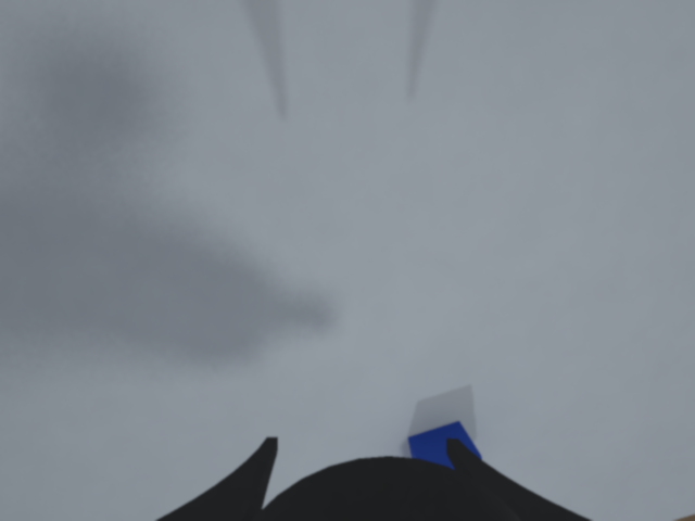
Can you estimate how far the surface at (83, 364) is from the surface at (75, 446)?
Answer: 0.062 m
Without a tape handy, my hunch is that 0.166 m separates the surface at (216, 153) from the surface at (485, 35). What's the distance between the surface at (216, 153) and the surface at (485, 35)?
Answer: 0.157 m
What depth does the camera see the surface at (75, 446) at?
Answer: 0.234 m
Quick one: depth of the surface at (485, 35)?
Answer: 0.199 m
